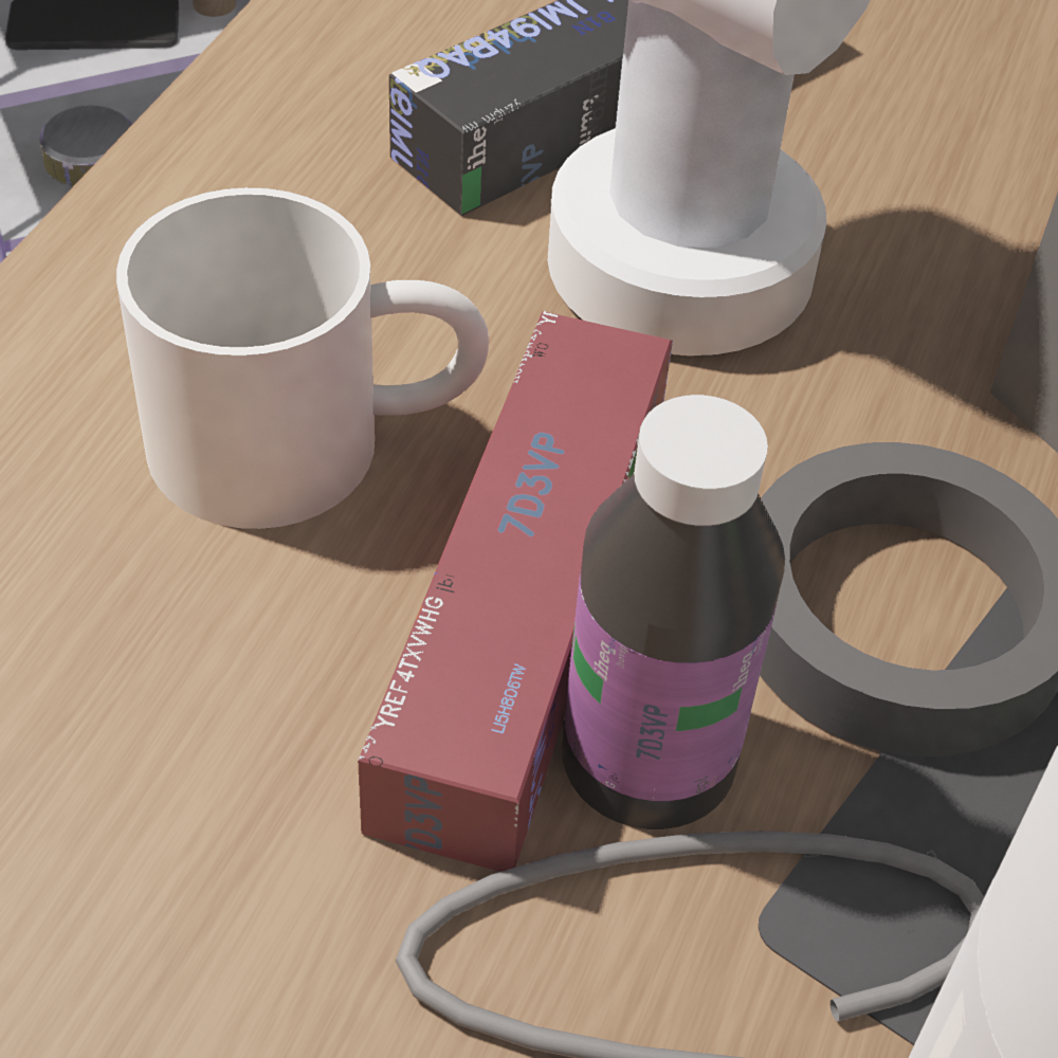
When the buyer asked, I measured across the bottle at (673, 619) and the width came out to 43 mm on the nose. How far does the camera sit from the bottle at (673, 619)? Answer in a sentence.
That's 382 mm.

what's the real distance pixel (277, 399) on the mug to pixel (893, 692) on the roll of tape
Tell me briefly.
Straight line: 172 mm.

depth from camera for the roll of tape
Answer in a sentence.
The camera is 446 mm from the roll of tape.

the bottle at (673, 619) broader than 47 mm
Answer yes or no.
no

